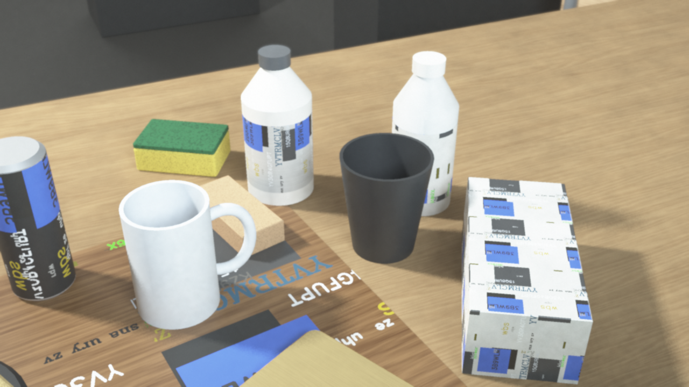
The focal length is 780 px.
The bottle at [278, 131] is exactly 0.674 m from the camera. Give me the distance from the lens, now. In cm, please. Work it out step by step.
Depth ~ 67.4 cm (your figure)
Answer: 67.4 cm
